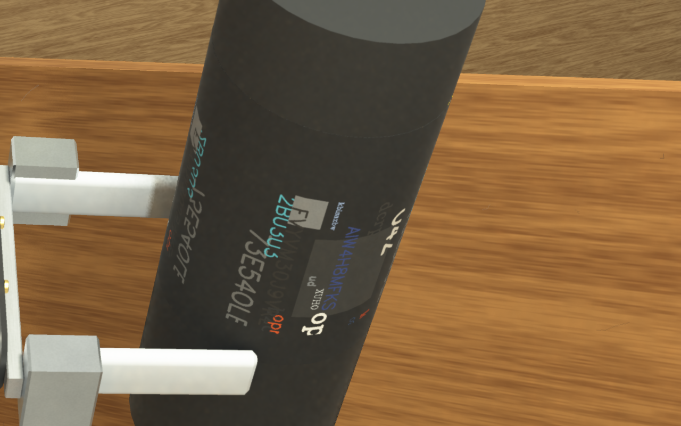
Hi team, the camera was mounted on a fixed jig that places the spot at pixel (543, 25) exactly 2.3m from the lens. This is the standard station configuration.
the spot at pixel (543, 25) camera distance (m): 2.3
